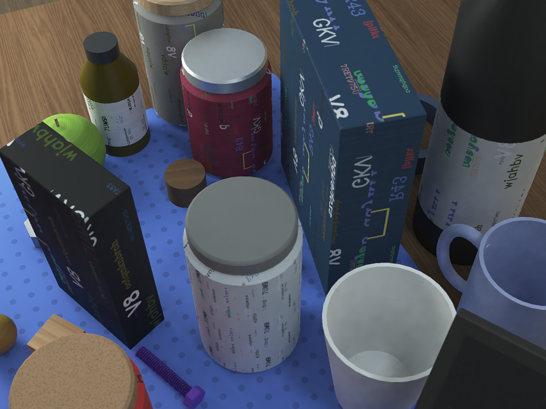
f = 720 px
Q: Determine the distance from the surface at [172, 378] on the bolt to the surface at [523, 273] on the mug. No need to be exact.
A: 11 inches
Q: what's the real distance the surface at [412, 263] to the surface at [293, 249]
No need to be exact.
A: 8 inches
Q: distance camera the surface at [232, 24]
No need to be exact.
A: 34 inches
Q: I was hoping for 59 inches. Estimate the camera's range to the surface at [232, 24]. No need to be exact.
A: 34 inches
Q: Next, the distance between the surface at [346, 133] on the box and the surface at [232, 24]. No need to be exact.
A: 17 inches
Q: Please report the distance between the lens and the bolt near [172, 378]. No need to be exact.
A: 22 inches
